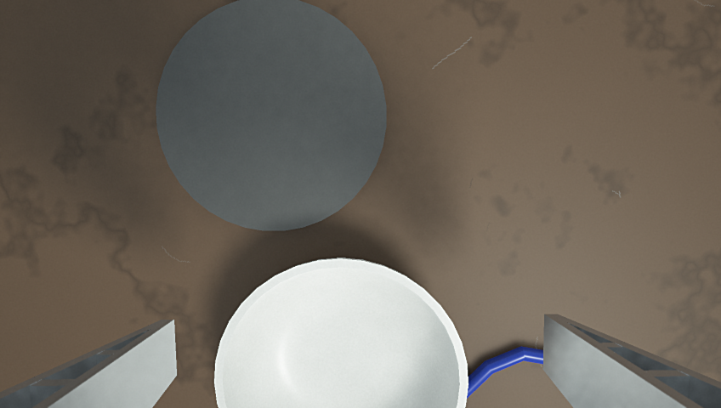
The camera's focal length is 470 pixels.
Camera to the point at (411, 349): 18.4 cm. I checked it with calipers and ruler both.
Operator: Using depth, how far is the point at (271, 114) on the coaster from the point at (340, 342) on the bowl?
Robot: 9.3 cm
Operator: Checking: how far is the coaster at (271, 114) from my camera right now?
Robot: 17.6 cm
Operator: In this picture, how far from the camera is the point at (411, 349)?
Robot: 18.4 cm
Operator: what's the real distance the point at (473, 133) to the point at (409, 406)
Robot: 10.9 cm
